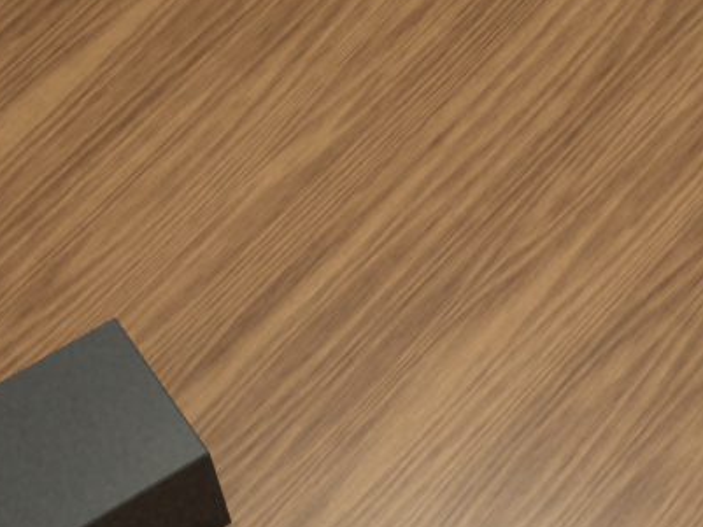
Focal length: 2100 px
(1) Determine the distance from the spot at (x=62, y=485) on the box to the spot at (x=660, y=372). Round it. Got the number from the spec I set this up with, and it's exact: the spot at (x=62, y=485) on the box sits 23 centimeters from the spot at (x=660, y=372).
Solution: 23 centimeters
